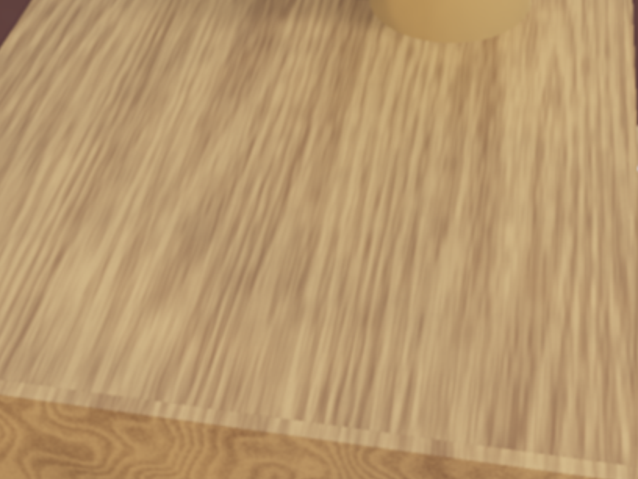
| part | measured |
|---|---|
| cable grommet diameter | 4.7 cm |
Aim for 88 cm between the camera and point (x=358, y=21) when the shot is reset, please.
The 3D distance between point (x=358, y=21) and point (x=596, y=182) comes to 15.7 cm.
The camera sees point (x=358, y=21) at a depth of 57.5 cm.
